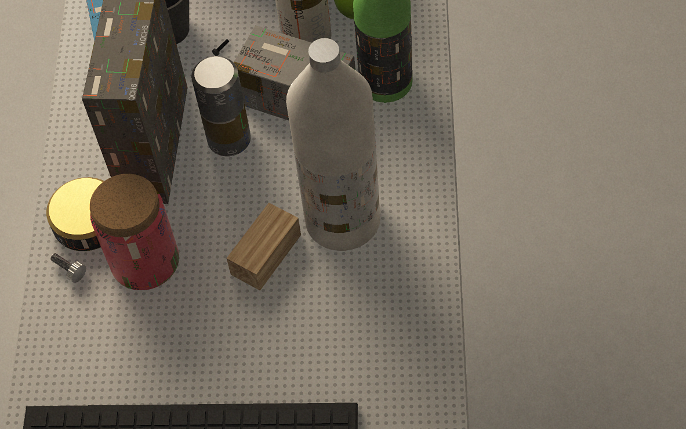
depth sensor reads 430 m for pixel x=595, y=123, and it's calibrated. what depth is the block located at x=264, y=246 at roughly 1.53 m
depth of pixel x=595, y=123 I think there's been a mix-up: it looks like 2.54 m, not 430 m.
